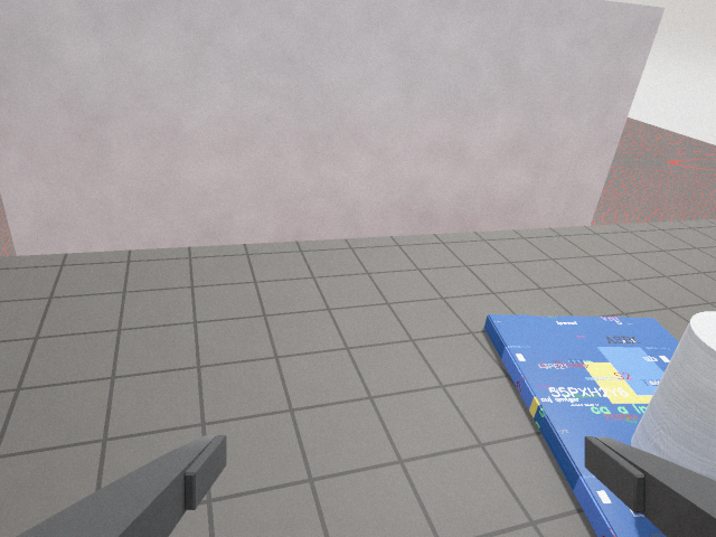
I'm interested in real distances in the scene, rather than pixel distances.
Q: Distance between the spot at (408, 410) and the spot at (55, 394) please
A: 19.6 cm
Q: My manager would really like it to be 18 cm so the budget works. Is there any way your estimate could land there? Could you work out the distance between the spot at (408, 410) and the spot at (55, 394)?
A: 19.6 cm
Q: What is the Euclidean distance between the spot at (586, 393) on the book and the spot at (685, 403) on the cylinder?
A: 7.4 cm
